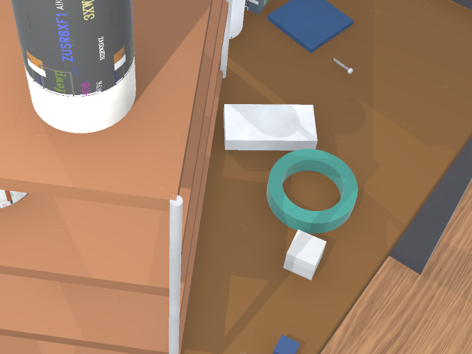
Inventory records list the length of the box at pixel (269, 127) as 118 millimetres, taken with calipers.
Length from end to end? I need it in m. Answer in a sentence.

The longest visible dimension of the box at pixel (269, 127) is 0.118 m.

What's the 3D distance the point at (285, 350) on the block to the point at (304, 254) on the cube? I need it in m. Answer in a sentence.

A straight line from the point at (285, 350) on the block to the point at (304, 254) on the cube would be 0.114 m long.

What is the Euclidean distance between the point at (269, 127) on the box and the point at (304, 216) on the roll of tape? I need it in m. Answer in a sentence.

The distance from the point at (269, 127) on the box to the point at (304, 216) on the roll of tape is 0.138 m.

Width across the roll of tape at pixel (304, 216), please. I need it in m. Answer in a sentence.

The physical width of the roll of tape at pixel (304, 216) comes out to 0.107 m.

